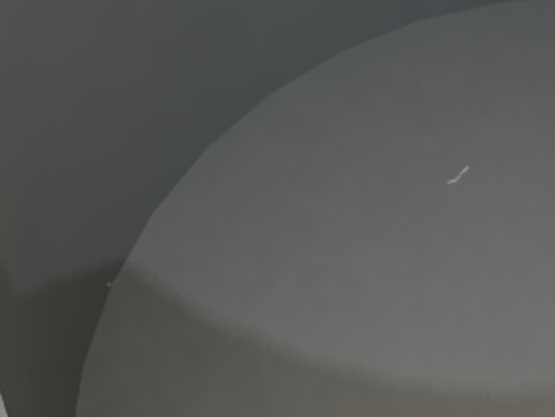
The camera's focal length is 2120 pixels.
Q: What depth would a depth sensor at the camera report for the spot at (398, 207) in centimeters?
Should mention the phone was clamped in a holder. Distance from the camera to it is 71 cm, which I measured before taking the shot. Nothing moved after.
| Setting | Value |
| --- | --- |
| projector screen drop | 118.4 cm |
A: That's given as 71 cm.
